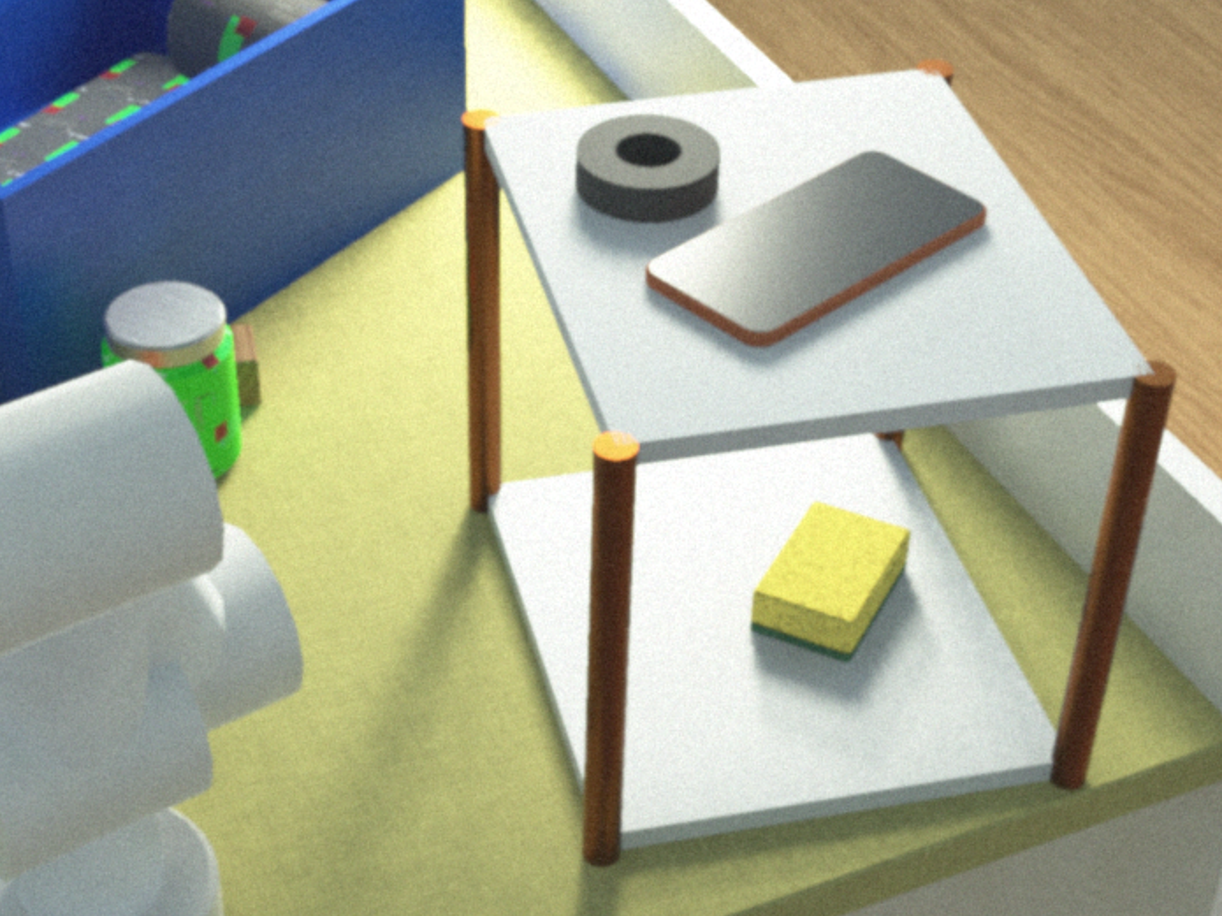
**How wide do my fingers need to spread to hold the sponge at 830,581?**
roughly 6.1 centimeters

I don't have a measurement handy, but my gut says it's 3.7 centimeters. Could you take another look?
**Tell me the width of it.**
roughly 6.1 centimeters

